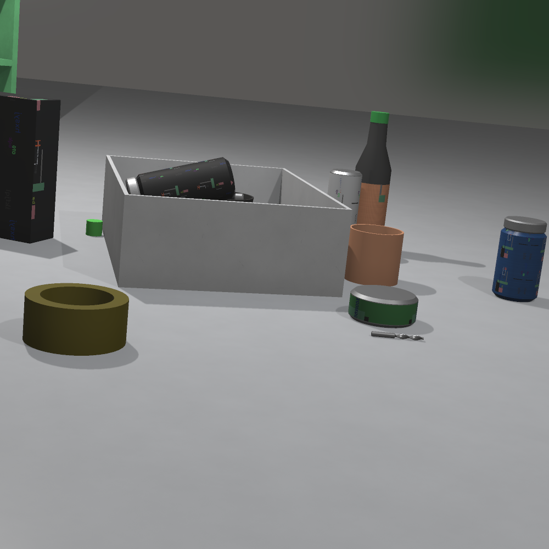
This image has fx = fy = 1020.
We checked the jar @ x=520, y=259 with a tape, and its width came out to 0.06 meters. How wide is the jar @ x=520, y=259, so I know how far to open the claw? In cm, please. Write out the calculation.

Real size = 6.0 cm (given)
No estimate is needed, so the answer is 6.0 cm.
